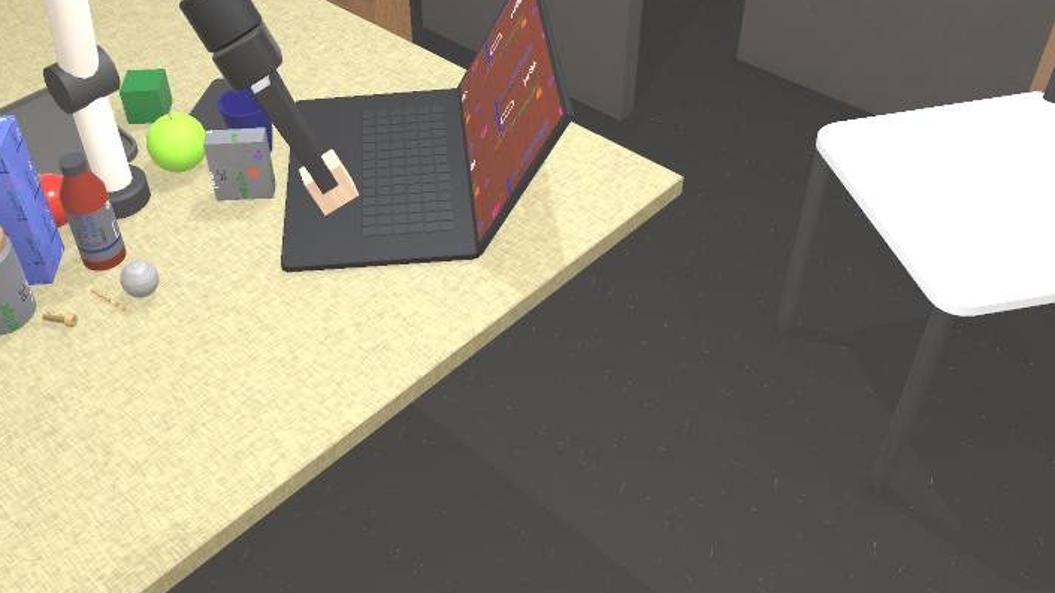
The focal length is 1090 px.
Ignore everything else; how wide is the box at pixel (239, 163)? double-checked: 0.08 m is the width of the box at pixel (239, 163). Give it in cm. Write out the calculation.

True size ≈ 8.0 cm (your figure)
There's nothing to calculate: the width is 8.0 cm.
